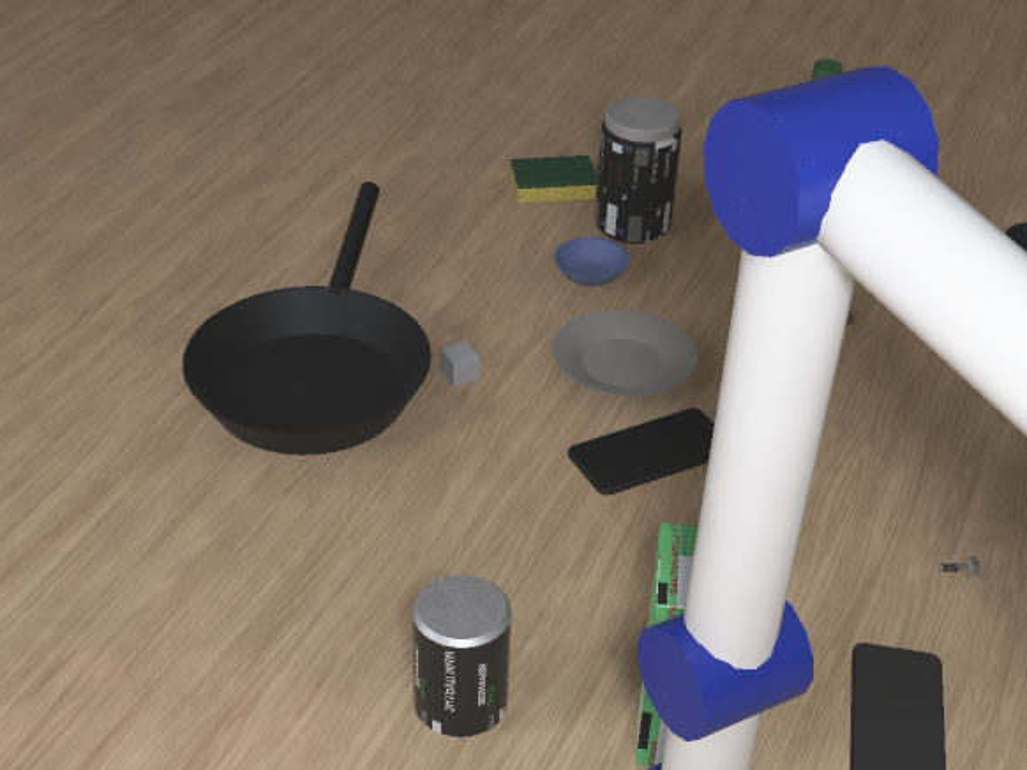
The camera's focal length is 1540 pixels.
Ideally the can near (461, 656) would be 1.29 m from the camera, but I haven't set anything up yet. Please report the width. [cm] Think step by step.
Distance from the camera ≈ 114.4 cm
Edge pixels: (413, 656), (509, 656)
Size in the image = 509 - 413 = 96 px
True size = distance from the camera · size in the image / focal length = 114.4 · 96 / 1540 = 7.1 cm
